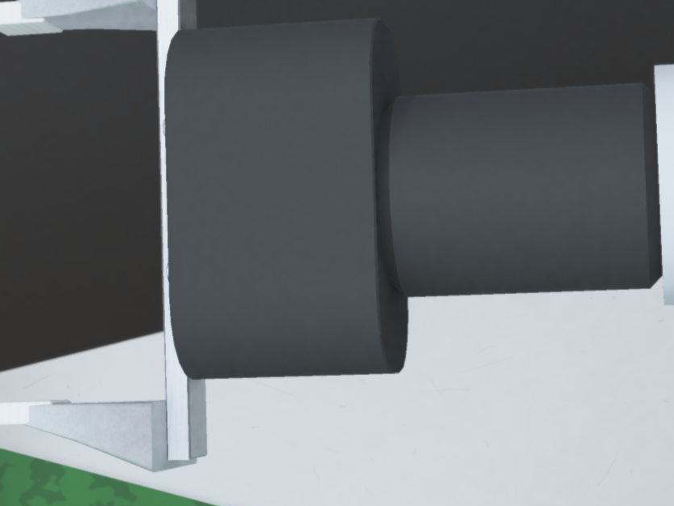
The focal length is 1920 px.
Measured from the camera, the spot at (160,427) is 17.9 in away.
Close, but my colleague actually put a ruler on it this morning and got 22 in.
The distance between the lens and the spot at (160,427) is 22 in.
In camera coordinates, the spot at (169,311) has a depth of 22.3 in.
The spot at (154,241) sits 49.6 in from the camera.
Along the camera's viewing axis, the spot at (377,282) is 21.1 in out.
